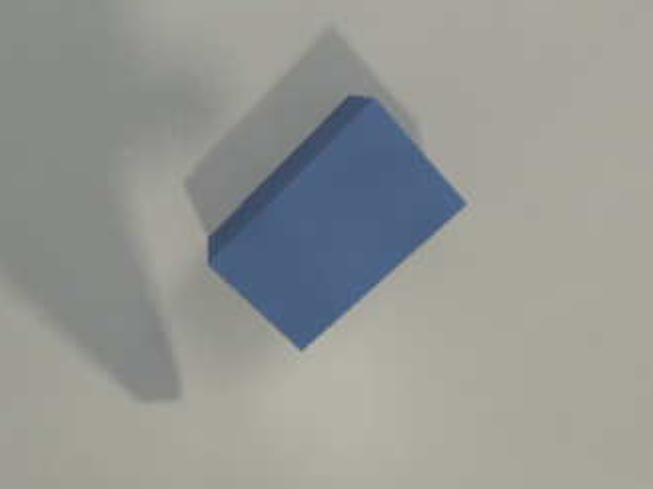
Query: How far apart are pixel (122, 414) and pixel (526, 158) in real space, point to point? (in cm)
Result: About 14cm.
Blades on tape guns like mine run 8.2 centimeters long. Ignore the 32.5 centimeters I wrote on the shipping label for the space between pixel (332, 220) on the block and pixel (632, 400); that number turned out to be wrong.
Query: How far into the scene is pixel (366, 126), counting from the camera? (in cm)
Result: About 14.2cm.
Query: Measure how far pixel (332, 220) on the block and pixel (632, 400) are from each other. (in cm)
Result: About 12.7cm.
